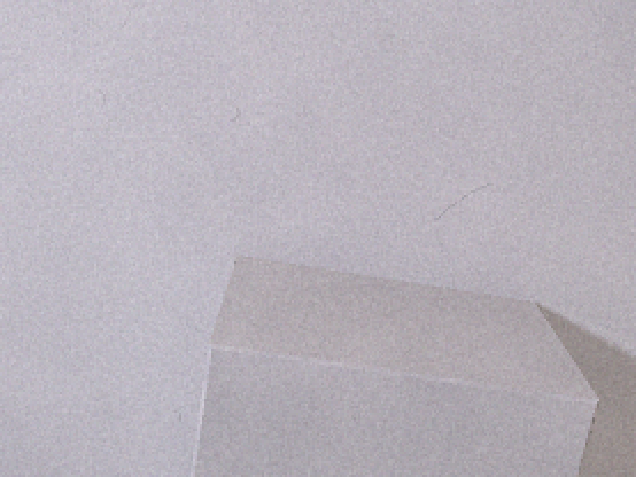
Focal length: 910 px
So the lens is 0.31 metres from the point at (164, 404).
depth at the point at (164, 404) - 0.31 metres
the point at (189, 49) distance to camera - 0.279 metres
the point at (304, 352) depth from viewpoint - 0.226 metres
